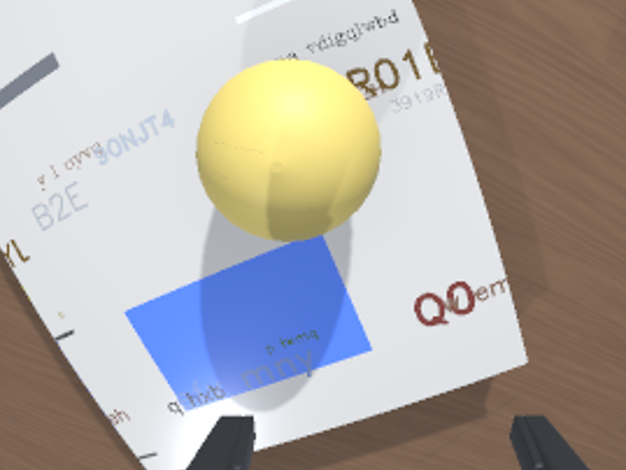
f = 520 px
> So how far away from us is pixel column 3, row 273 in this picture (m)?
The camera is separated from pixel column 3, row 273 by 0.168 m.
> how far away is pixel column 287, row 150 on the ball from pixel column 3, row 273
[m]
Straight-line distance, pixel column 287, row 150 on the ball to pixel column 3, row 273: 0.135 m.
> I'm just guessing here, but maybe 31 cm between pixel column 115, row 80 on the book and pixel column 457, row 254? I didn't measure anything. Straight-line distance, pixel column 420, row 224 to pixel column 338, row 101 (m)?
Measured in 3D, the distance from pixel column 420, row 224 to pixel column 338, row 101 is 0.051 m.
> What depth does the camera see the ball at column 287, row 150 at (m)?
The distance from the camera to the ball at column 287, row 150 is 0.093 m.
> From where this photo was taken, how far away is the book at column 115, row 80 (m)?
In camera coordinates, the book at column 115, row 80 has a depth of 0.129 m.
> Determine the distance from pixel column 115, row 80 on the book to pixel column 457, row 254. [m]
Taking depth into account, pixel column 115, row 80 on the book and pixel column 457, row 254 are 0.104 m apart.
